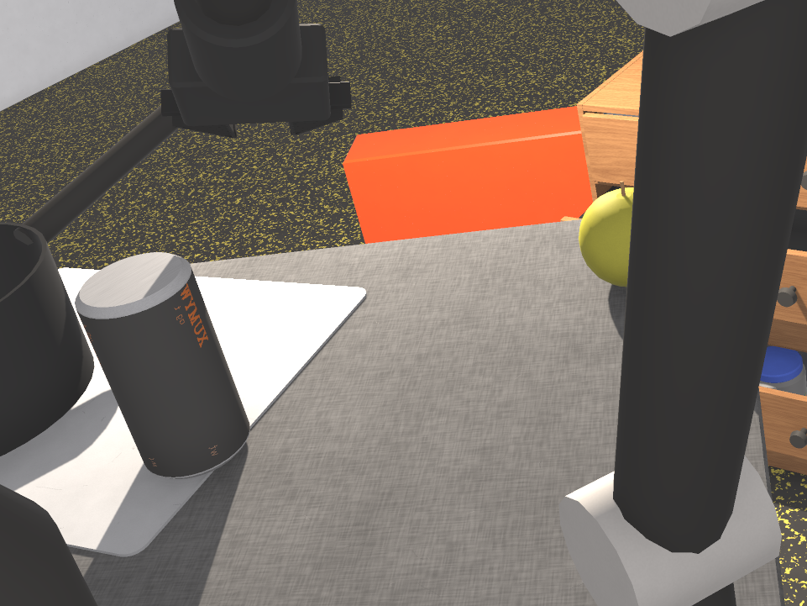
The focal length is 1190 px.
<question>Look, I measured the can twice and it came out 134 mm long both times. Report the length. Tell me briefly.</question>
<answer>134 mm end to end.</answer>
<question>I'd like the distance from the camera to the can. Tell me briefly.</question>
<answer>That's 663 mm.</answer>
